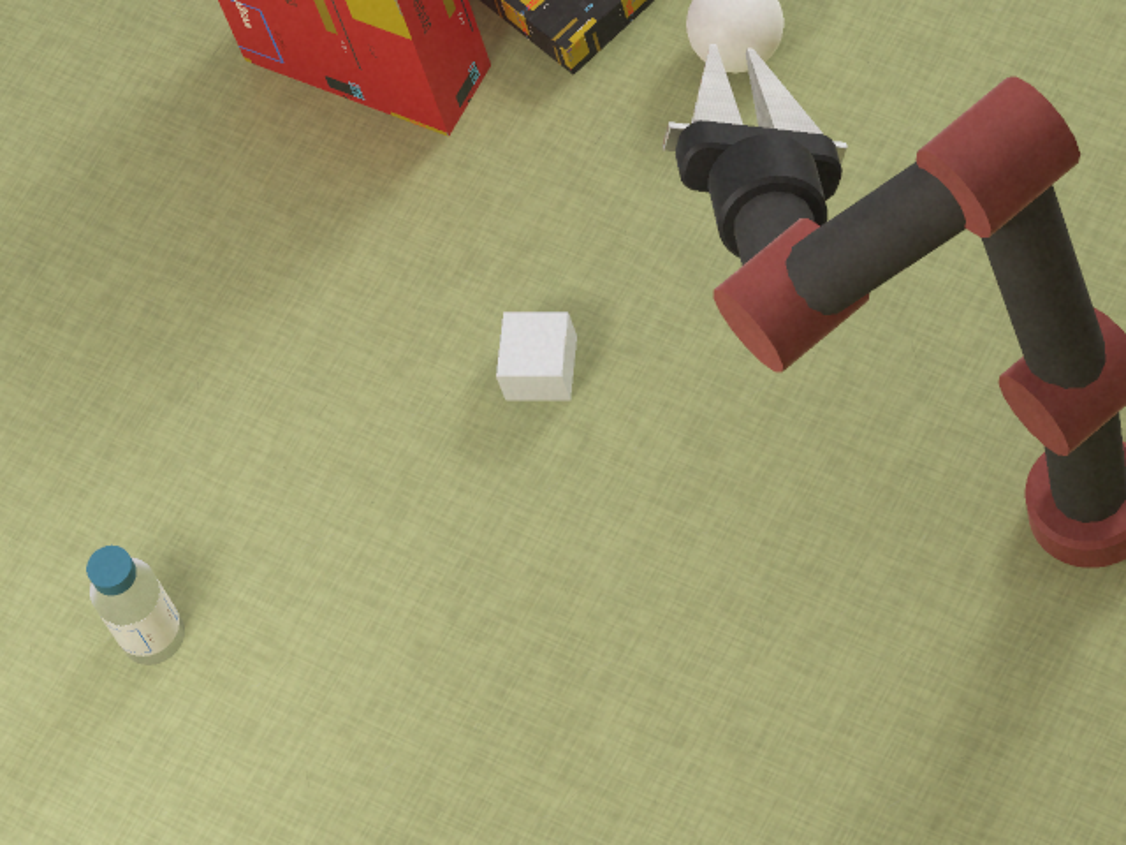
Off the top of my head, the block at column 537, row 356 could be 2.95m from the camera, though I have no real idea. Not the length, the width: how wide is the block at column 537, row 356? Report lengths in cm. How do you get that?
Distance from the camera ≈ 271.6 cm
Edges: (498, 356), (574, 356)
Size in pixels = 574 - 498 = 76 px
Focal length ≈ 4050 px
Physical size = distance from the camera · size in pixels / focal length = 271.6 · 76 / 4050 = 5.1 cm
